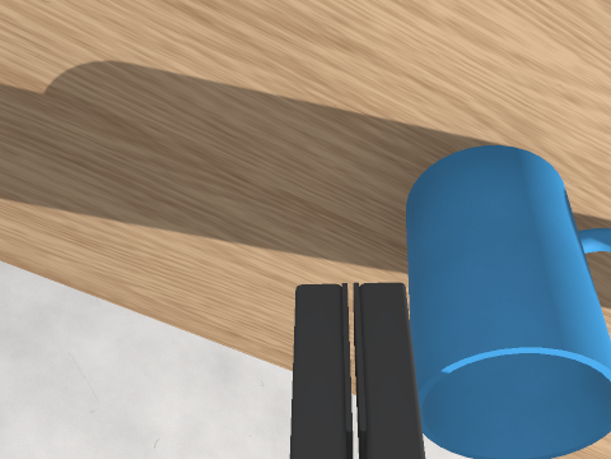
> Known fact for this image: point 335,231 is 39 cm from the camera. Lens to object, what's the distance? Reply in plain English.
Point 335,231 sits 39 cm from the camera.
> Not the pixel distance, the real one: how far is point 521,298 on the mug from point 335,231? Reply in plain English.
Measured point to point, point 521,298 on the mug and point 335,231 are 14 cm apart.
